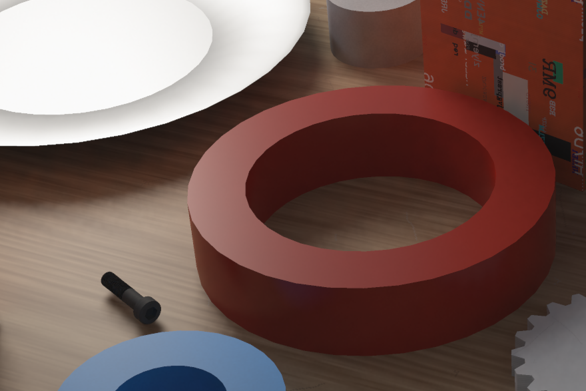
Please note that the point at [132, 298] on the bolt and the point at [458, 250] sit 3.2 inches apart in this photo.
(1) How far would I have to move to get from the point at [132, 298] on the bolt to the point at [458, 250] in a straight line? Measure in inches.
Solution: 3.2 inches
